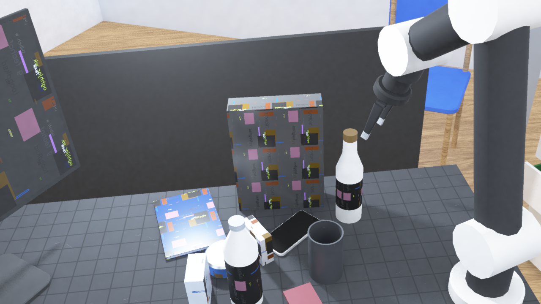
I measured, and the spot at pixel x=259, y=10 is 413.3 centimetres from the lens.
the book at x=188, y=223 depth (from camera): 125.5 centimetres.
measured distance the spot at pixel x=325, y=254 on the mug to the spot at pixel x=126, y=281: 42.9 centimetres.
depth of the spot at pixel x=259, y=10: 413.3 centimetres.
